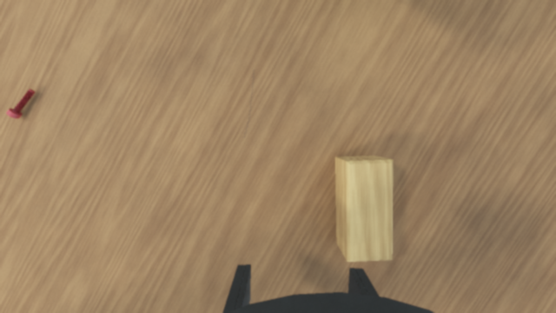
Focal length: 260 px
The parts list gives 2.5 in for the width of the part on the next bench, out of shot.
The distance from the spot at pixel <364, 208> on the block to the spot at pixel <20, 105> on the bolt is 7.5 in.
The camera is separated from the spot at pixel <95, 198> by 5.8 in.
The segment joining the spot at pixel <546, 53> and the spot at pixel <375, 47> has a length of 3.8 in.
